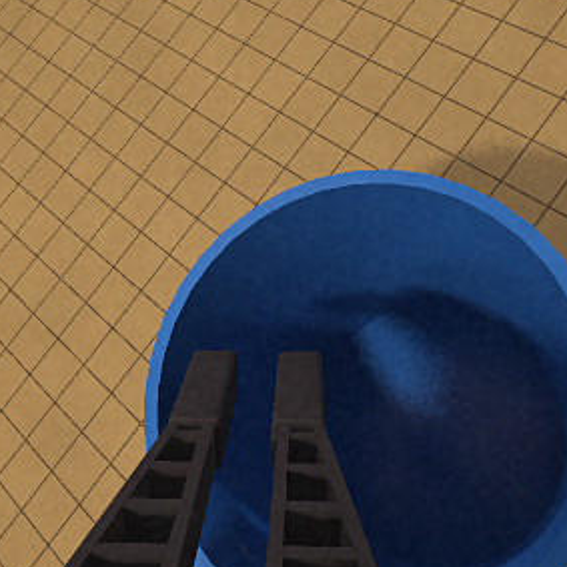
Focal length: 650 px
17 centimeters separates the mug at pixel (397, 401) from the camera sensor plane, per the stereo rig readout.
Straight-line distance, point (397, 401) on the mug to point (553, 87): 10 centimeters.
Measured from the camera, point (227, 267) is 11 centimeters away.
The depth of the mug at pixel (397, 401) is 17 centimeters.
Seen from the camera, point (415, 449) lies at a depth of 17 centimeters.
